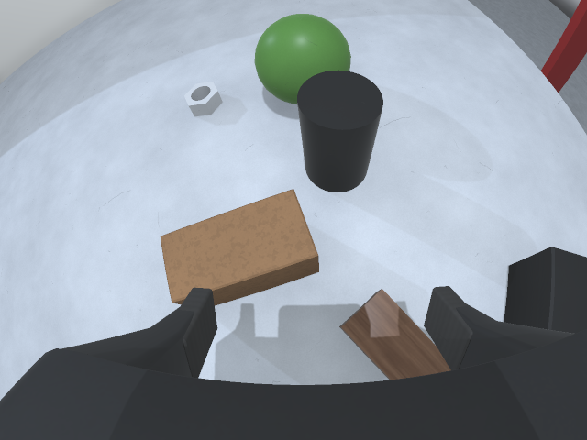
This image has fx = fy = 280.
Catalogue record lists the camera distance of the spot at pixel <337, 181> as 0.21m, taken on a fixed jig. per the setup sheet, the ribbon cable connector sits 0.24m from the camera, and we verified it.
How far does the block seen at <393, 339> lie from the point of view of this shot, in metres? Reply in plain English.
Depth: 0.165m.
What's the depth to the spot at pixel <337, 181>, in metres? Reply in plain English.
That's given as 0.21m.
